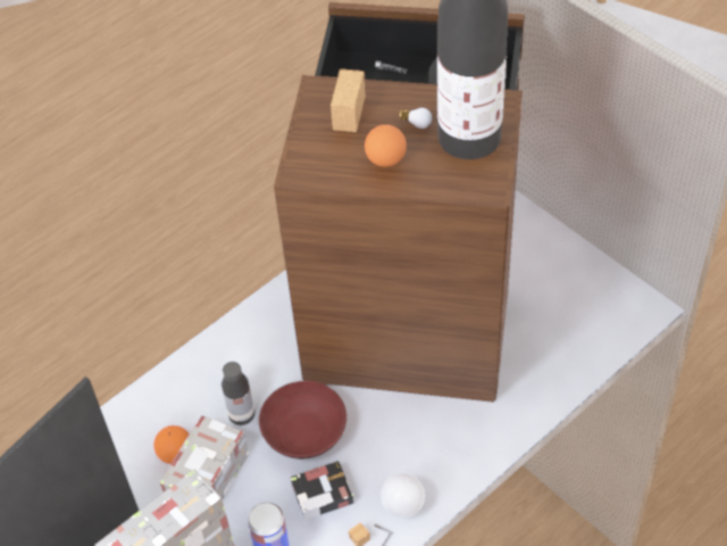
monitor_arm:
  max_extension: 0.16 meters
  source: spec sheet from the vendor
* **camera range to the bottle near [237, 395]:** 2.06 meters
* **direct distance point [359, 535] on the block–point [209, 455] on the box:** 0.26 meters
